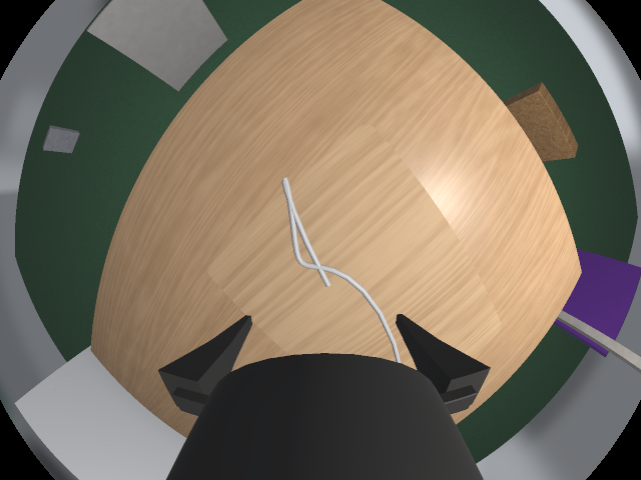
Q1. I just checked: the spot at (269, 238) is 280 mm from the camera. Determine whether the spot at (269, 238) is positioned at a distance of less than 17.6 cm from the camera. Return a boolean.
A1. false

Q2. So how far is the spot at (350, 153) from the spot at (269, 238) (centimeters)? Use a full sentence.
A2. The distance from the spot at (350, 153) to the spot at (269, 238) is 14.8 cm.

